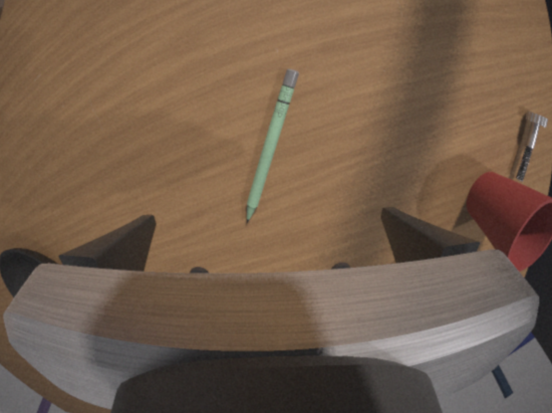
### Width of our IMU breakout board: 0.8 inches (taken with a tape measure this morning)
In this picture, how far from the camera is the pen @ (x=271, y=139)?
6.8 inches.

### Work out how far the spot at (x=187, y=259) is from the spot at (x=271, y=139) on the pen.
5.2 inches.

